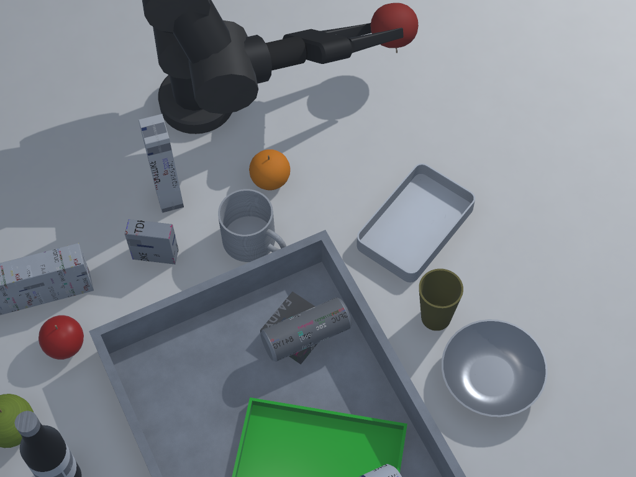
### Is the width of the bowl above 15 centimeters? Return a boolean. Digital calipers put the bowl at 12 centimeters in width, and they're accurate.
false

